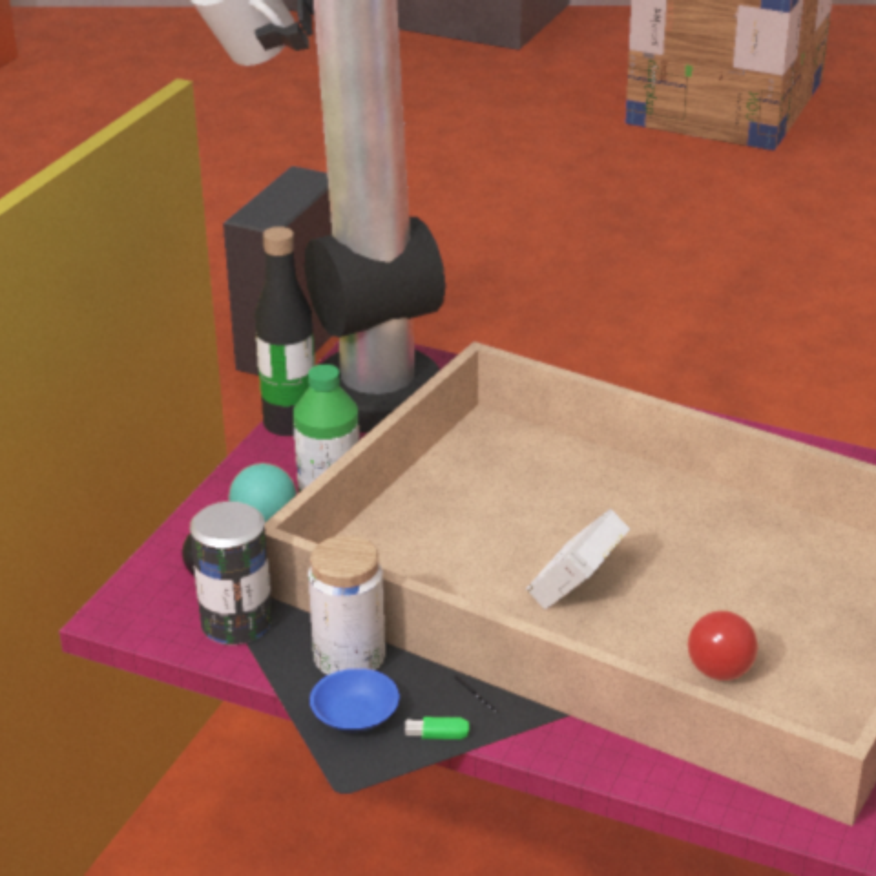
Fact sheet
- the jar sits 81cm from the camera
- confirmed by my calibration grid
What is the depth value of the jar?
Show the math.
Distance = 81.0 cm (as stated)
So the depth is 81.0 cm.
